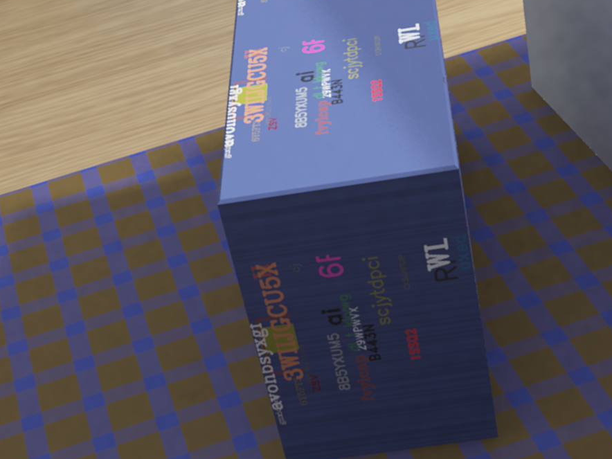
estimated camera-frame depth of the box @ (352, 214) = 35 centimeters.
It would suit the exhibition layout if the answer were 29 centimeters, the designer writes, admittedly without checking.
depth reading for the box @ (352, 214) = 35 centimeters.
